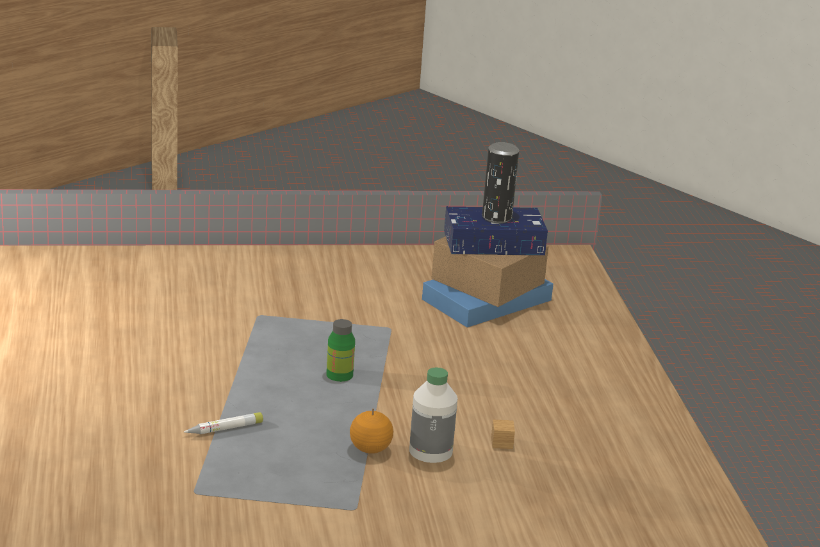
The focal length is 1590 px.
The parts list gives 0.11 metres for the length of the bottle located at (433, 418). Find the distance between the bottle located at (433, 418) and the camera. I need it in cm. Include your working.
Actual size ≈ 11.0 cm, as given
Edges: (430, 462), (437, 367)
Size in pixels = sqrt((437 - 430)^2 + (462 - 367)^2) = 95 px
Distance = focal length * actual size / size in pixels = 1590 * 11.0 / 95 = 184.1 cm
